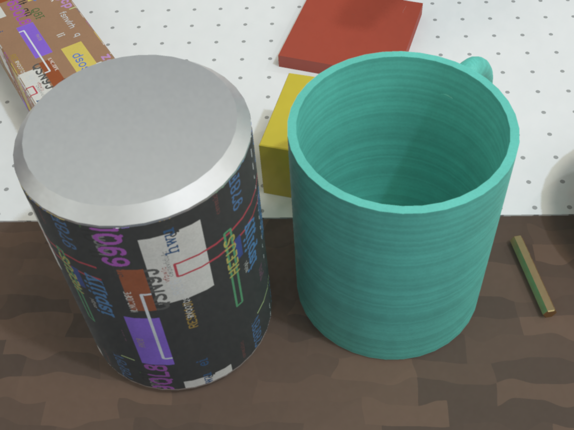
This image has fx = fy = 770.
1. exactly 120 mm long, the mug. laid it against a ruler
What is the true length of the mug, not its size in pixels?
120 mm
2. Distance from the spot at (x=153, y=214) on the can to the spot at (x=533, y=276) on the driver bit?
About 179 mm
